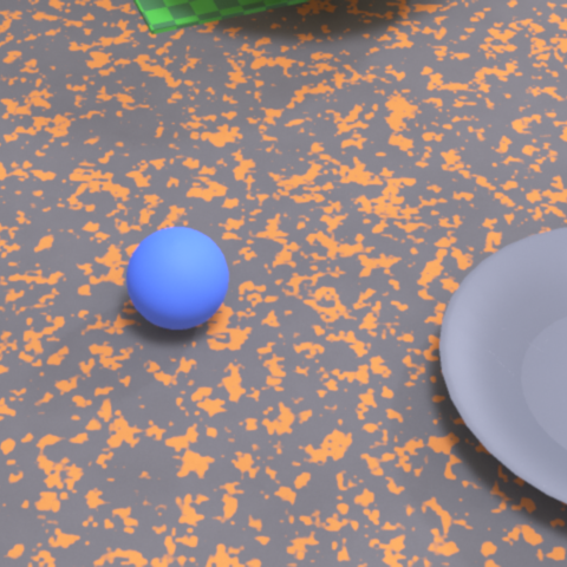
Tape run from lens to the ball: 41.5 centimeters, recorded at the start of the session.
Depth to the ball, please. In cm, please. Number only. 41.5
